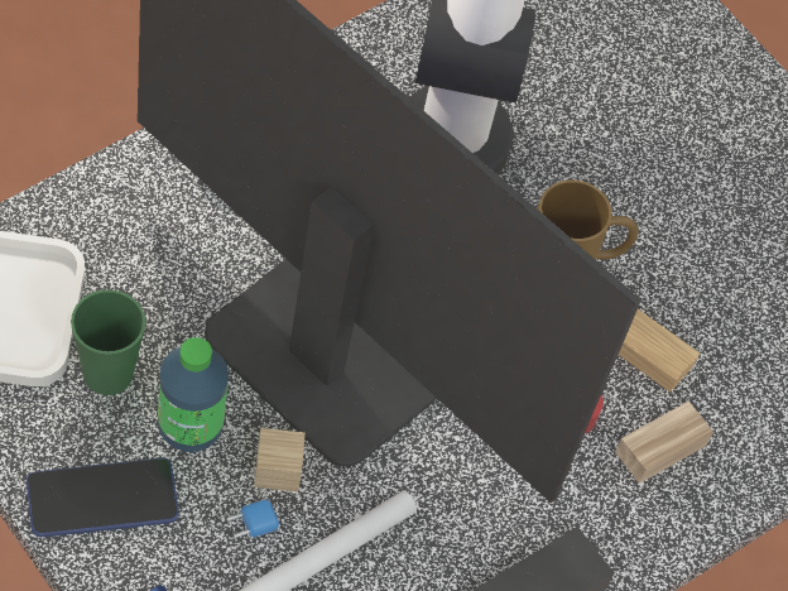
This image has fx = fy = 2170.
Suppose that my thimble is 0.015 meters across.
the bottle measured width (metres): 0.06
